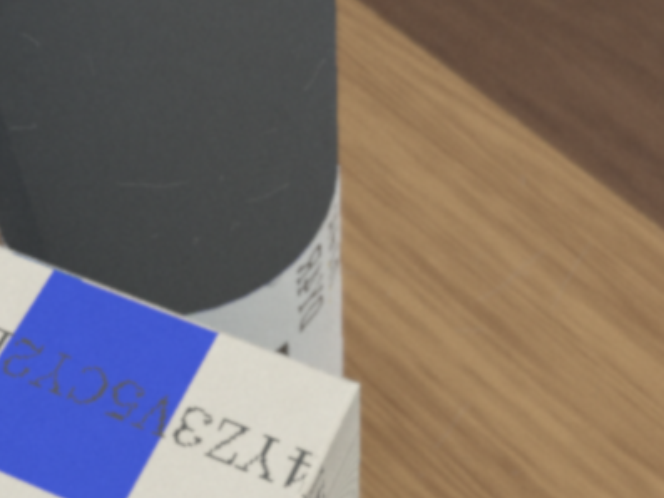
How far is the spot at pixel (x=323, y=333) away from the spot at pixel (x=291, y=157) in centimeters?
A string stretched from the spot at pixel (x=323, y=333) to the spot at pixel (x=291, y=157) would measure 9.1 centimeters.
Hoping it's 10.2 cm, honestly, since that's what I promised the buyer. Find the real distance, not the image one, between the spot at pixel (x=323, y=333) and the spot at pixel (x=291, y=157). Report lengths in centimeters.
The straight-line distance between the spot at pixel (x=323, y=333) and the spot at pixel (x=291, y=157) is 9.1 centimeters.
